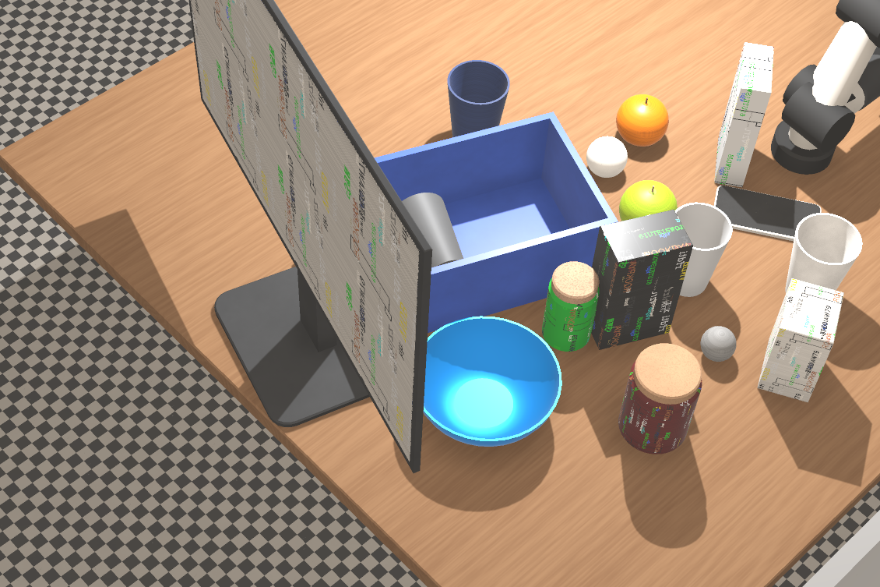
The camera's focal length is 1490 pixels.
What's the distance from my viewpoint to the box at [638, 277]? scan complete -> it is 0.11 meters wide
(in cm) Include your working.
Physical size ≈ 11.0 cm (from the question)
Edge pixels: (599, 279), (683, 280)
Size in pixels = √((683 − 599)² + (280 − 279)²) = 84 px
Depth = focal length × physical size / size in pixels = 1490 × 11.0 / 84 = 195.1 cm
